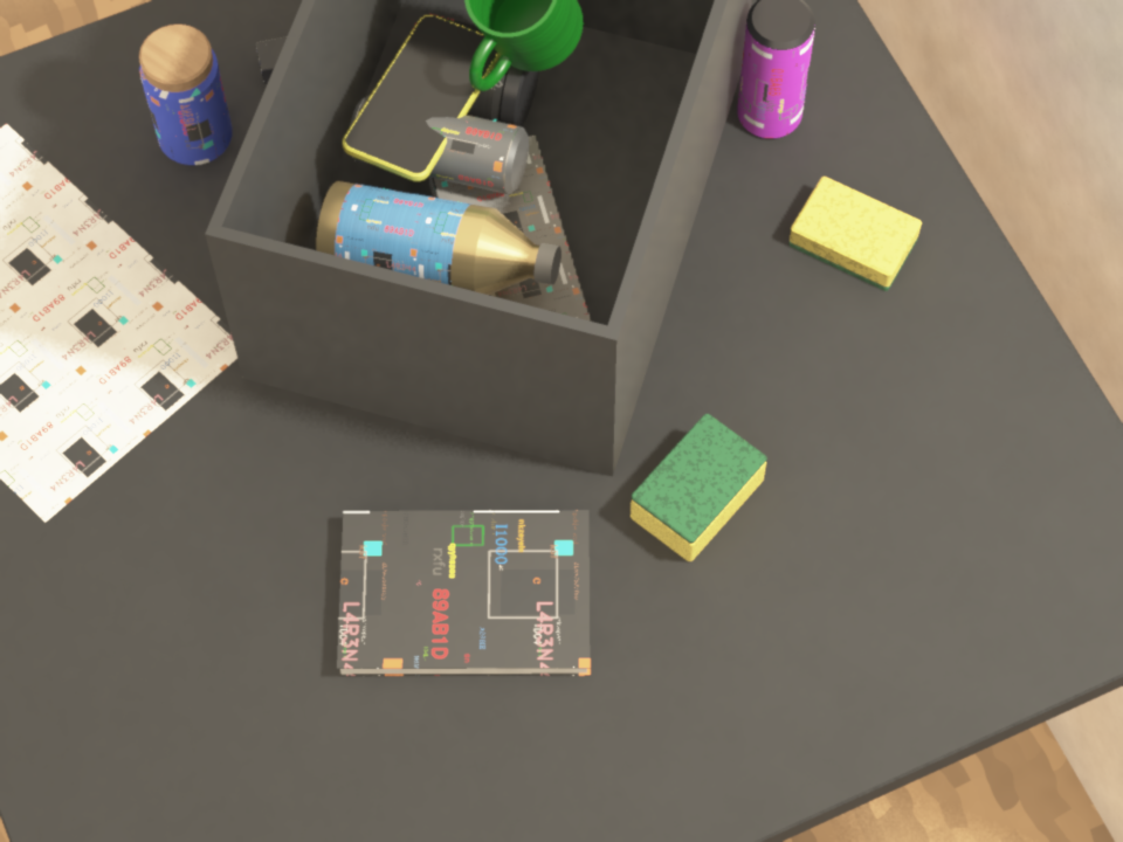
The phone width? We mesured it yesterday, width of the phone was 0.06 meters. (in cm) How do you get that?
Physical size ≈ 6.0 cm, as given
Answer: 6.0 cm
